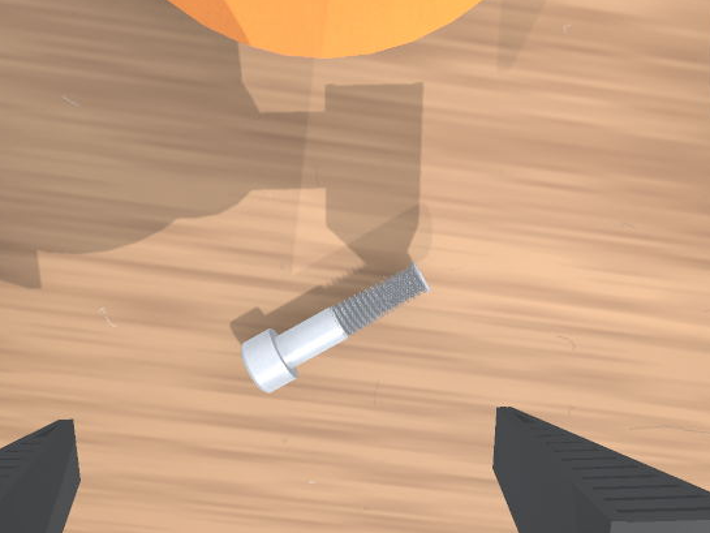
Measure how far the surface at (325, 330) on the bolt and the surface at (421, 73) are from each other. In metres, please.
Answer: Approximately 0.071m
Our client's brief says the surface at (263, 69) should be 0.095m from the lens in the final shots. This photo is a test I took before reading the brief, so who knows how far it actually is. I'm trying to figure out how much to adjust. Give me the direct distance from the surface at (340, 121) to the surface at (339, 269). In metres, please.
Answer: Approximately 0.04m
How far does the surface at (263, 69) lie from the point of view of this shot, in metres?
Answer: Approximately 0.175m
